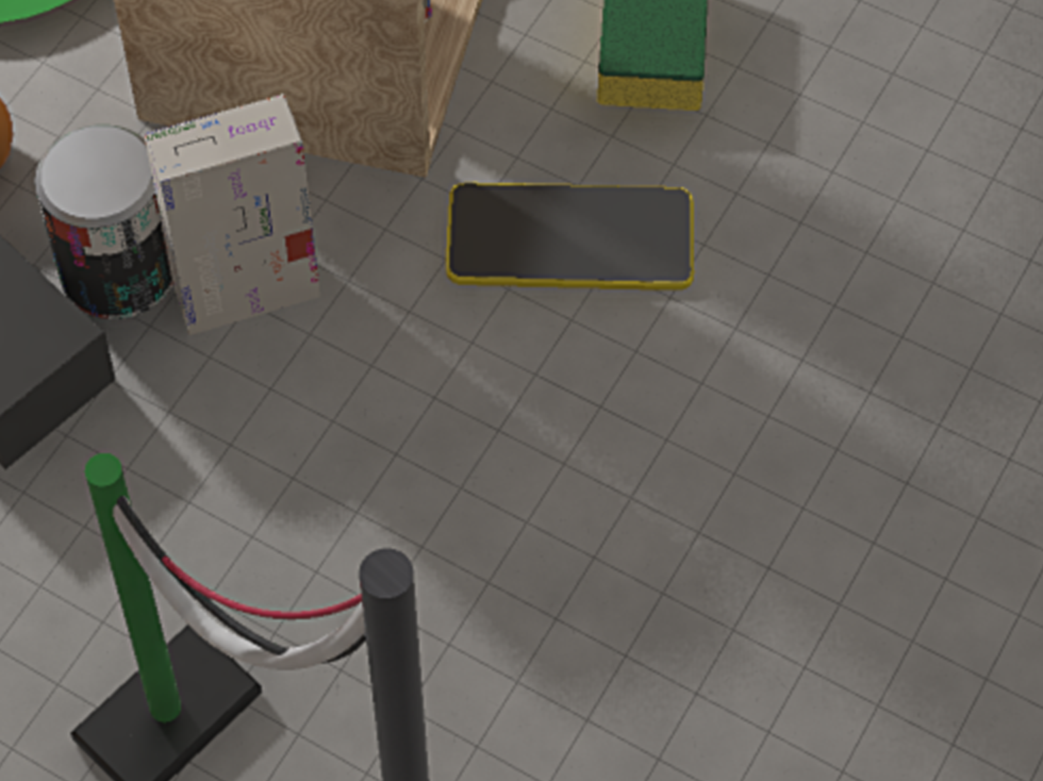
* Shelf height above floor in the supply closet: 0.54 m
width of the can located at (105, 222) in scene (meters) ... 0.07
